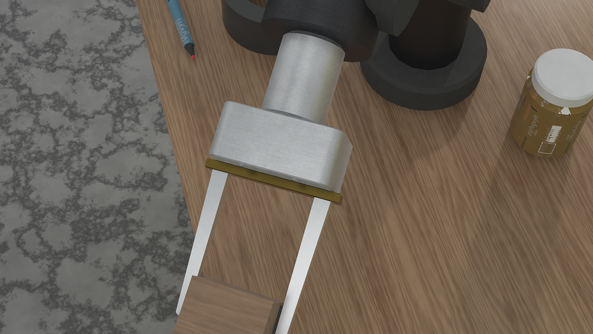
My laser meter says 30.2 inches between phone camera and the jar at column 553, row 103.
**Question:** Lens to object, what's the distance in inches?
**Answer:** 30.2

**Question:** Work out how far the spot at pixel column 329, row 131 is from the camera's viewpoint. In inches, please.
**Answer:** 20

